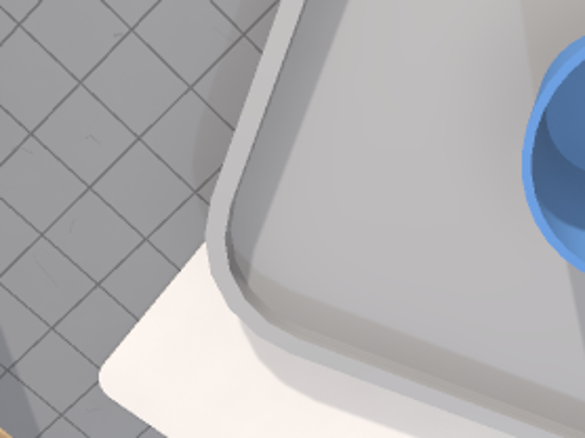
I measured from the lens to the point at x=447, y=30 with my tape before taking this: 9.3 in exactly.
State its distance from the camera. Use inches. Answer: 9.3 in
